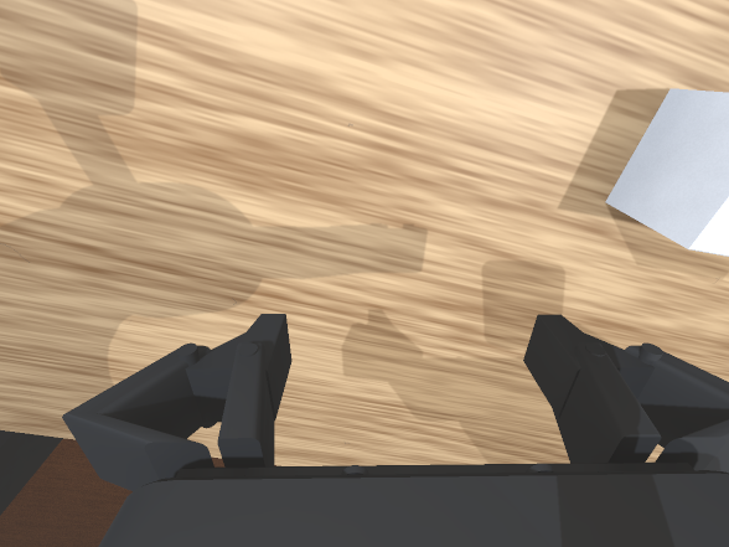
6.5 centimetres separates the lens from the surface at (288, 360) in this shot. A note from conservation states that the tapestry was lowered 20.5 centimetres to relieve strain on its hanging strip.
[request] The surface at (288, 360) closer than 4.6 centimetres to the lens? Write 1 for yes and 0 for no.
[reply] 0
